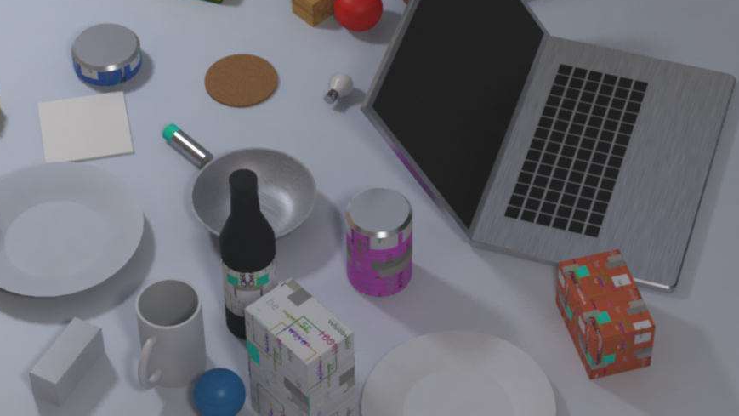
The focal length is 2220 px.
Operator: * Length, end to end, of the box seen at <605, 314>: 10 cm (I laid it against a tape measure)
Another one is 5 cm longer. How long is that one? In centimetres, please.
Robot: 15 cm.
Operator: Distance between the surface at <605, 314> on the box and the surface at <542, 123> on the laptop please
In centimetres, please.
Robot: Around 26 cm.
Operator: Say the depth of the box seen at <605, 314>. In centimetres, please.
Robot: Around 179 cm.
